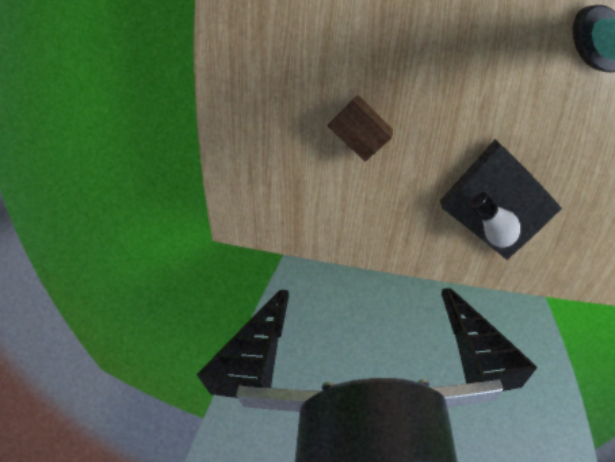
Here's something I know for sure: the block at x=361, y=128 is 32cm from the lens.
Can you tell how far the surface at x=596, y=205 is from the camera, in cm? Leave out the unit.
30.7
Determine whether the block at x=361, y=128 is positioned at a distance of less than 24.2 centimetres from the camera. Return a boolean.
False
